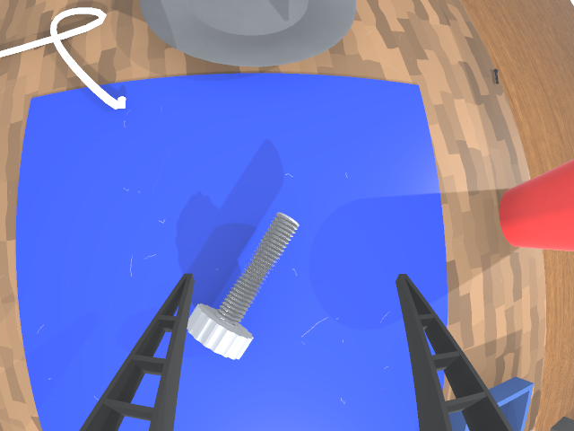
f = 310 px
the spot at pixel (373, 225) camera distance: 0.217 m
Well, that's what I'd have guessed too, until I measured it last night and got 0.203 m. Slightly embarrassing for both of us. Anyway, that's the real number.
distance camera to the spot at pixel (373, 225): 0.203 m
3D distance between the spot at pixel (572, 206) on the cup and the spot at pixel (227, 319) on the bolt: 0.228 m
